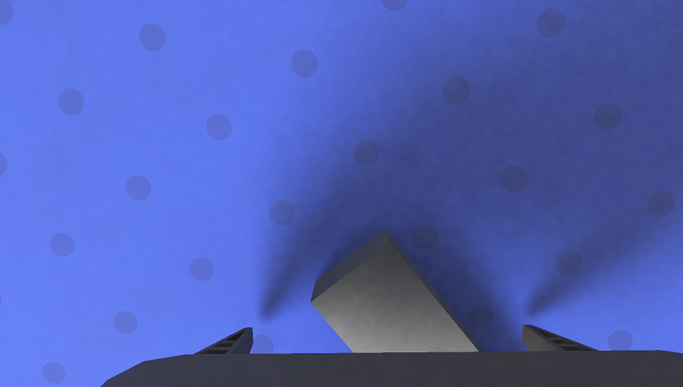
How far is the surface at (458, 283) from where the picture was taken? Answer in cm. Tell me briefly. Roughly 13.7 centimetres.
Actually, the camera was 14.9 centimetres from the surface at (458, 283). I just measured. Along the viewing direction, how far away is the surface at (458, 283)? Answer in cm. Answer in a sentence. It's 14.9 centimetres away.
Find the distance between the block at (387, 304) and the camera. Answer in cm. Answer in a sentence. The depth is 13.2 centimetres.
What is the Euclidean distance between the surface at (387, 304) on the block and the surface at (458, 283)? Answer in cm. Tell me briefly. 3.3 centimetres
